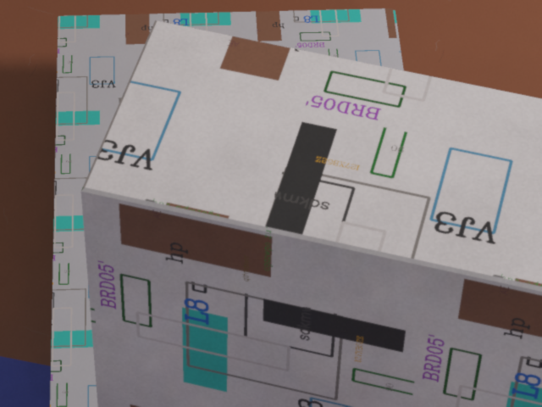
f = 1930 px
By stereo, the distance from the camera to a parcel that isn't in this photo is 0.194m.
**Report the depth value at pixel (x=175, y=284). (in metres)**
around 0.483m

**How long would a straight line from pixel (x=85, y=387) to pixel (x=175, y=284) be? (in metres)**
around 0.192m

